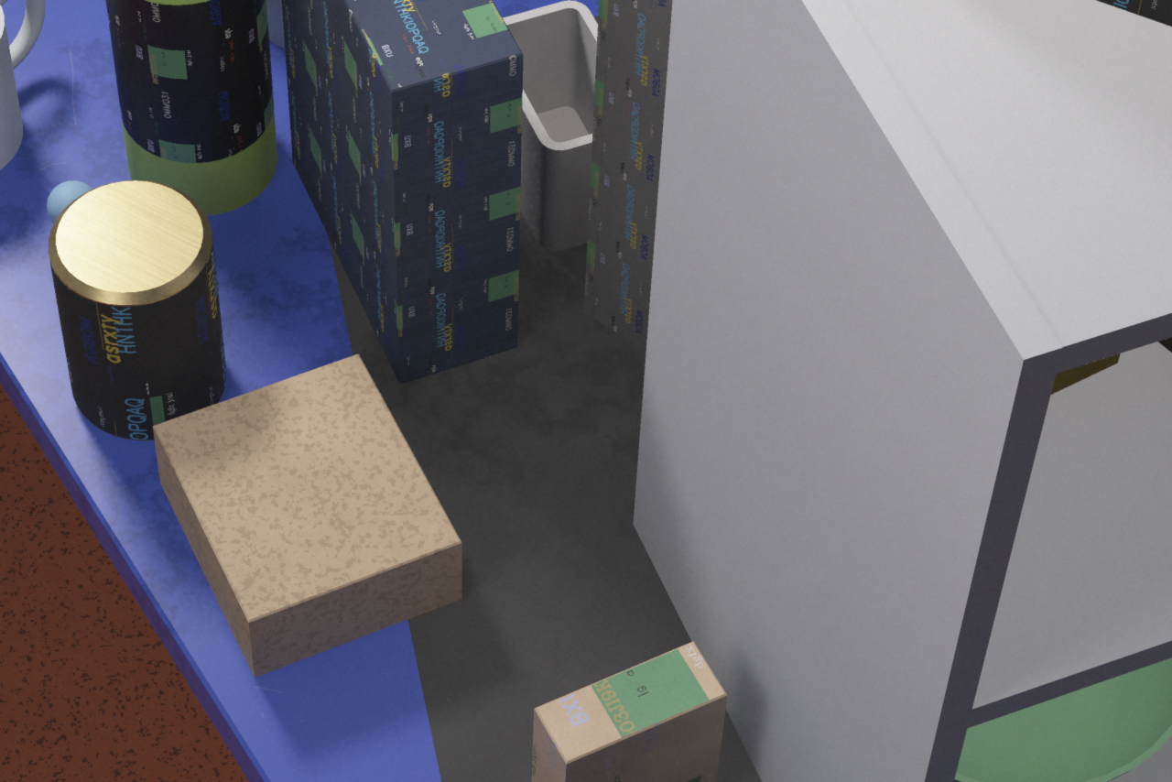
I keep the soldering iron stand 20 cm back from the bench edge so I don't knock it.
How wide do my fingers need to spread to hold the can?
7 cm
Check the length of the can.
12 cm
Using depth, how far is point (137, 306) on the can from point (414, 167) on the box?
14 cm
